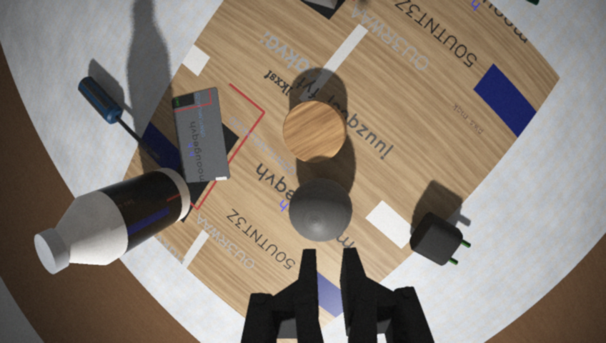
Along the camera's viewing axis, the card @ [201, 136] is 26.4 centimetres out.
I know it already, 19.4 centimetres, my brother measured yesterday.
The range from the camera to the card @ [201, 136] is 19.4 centimetres.
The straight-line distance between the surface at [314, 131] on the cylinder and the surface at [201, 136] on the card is 8.5 centimetres.
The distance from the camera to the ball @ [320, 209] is 14.9 centimetres.
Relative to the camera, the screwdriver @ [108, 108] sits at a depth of 19.2 centimetres.
